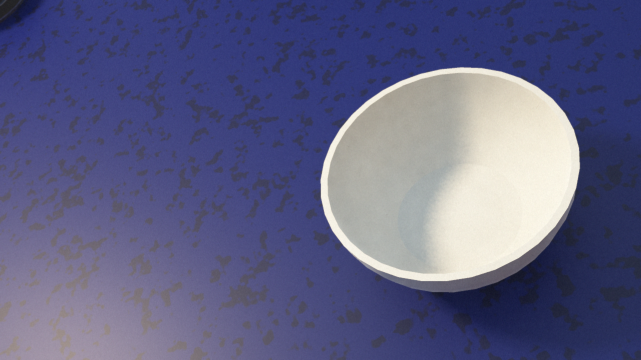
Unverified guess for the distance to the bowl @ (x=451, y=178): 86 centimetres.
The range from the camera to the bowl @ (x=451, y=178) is 34 centimetres.
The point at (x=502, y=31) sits 38 centimetres from the camera.
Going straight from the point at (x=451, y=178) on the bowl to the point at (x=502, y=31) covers 10 centimetres.
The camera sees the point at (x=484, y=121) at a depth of 33 centimetres.
